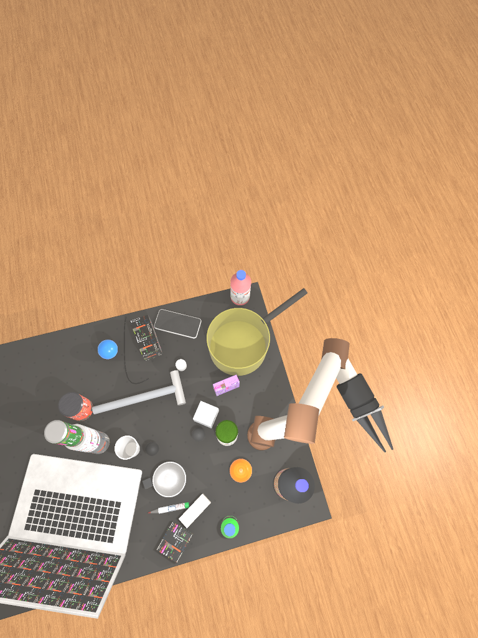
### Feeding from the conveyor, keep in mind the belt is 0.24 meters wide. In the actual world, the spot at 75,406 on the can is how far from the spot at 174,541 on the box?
0.49 meters

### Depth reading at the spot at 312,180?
2.72 meters

